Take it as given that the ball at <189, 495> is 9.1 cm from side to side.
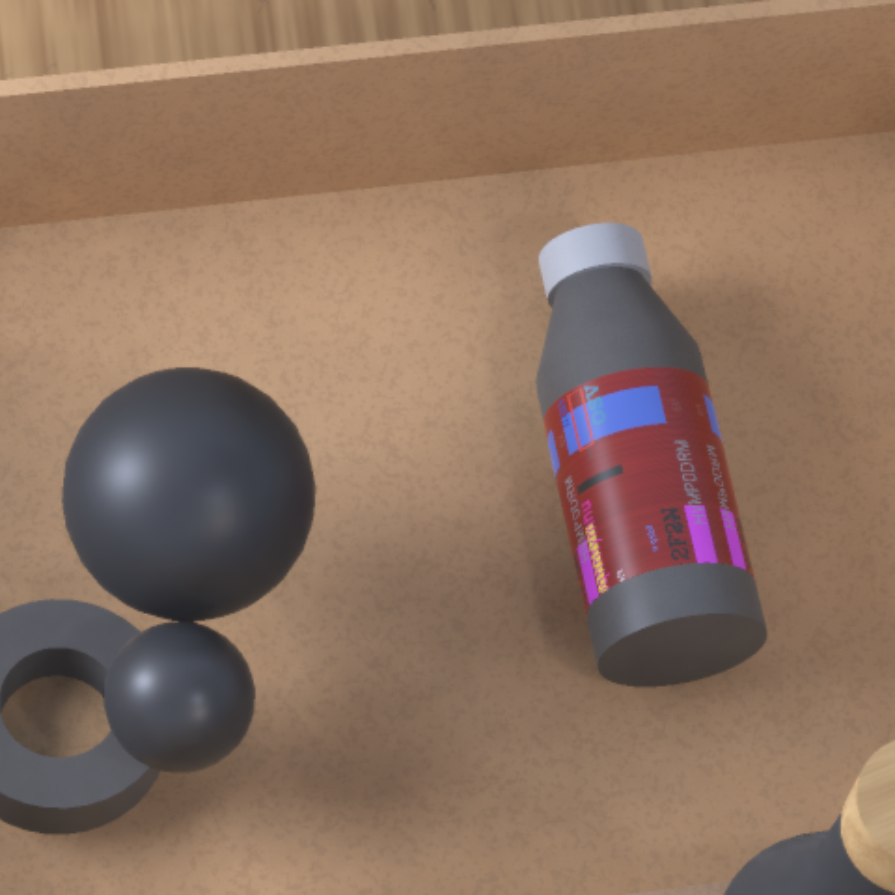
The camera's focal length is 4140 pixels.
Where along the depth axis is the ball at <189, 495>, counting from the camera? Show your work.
Real size = 9.1 cm (from the question)
Edges: (62, 494), (314, 494)
Size in pixels = 314 - 62 = 252 px
Depth = focal length * real size / size in pixels = 4140 * 9.1 / 252 = 149.5 cm
